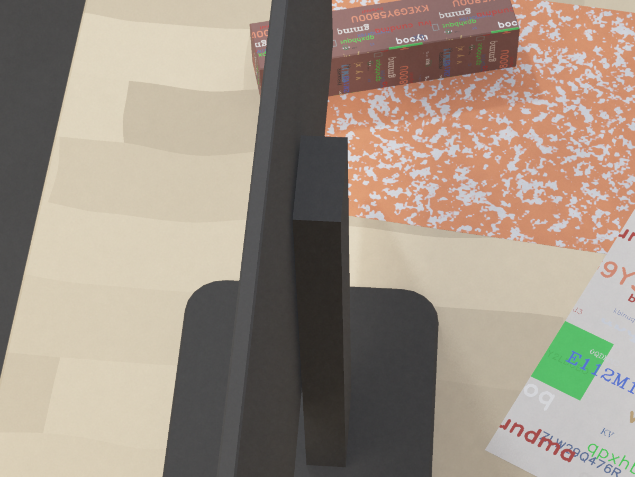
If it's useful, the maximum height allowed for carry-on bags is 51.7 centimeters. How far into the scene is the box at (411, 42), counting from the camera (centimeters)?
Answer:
~136.2 centimeters.
